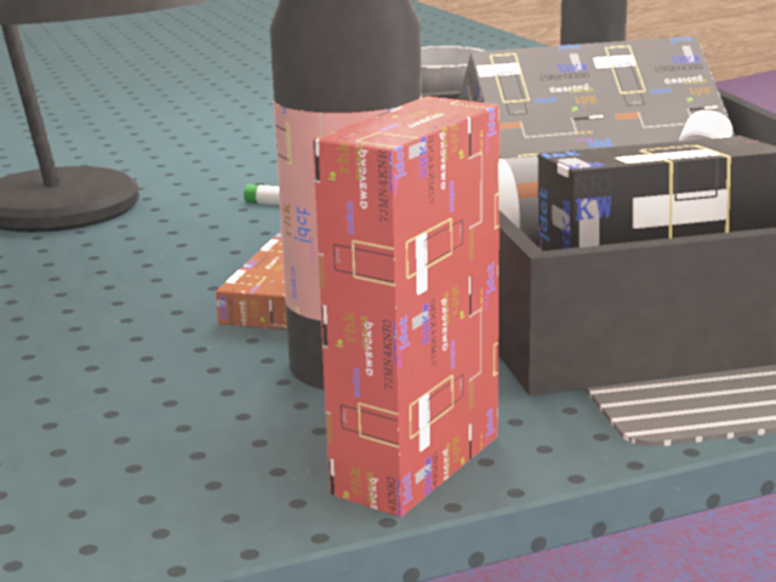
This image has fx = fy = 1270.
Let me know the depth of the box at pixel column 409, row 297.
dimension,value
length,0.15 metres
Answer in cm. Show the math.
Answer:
Physical size = 15.0 cm (given)
Edges: (406, 104), (406, 512)
Size in the image = 512 - 104 = 408 px
Distance = focal length * physical size / size in the image = 1270 * 15.0 / 408 = 46.7 cm
